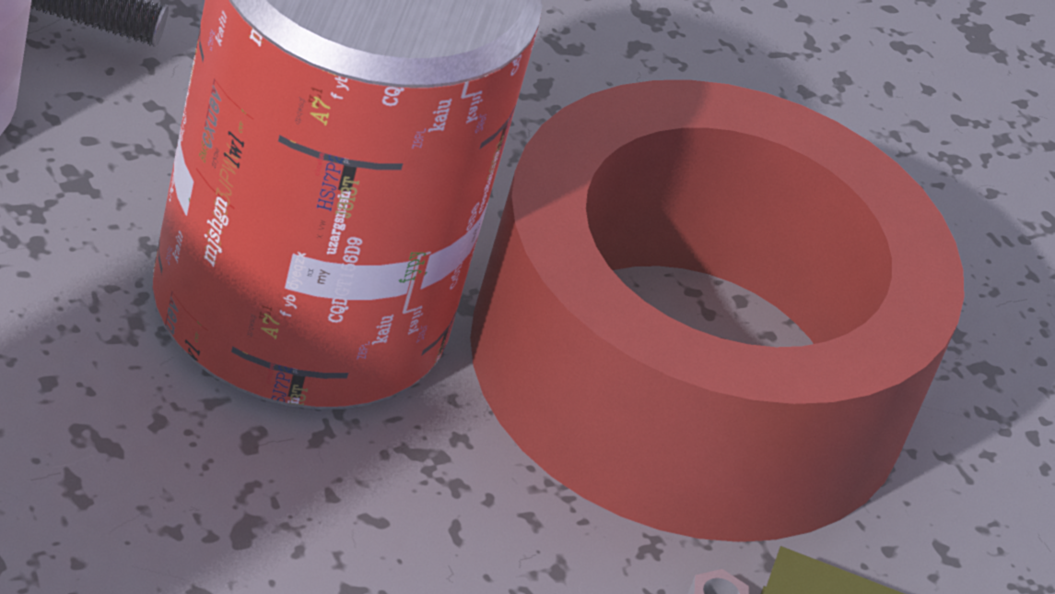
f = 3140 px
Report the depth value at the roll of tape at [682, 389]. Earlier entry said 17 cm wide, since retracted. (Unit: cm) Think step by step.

Physical size: about 10.8 cm
Edge pixels: (497, 235), (928, 387)
Size in pixels = sqrt((928 - 497)^2 + (387 - 235)^2) = 457 px
Distance = focal length * physical size / size in pixels = 3140 * 10.8 / 457 = 74.2 cm
